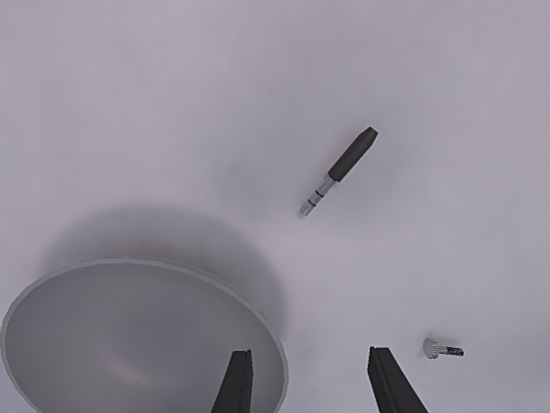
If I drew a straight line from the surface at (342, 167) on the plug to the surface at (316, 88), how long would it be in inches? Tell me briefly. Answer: Roughly 1.8 inches.
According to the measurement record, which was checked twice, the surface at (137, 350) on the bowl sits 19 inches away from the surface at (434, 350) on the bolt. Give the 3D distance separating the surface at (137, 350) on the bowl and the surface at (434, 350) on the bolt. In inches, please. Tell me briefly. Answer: I get 19 inches.
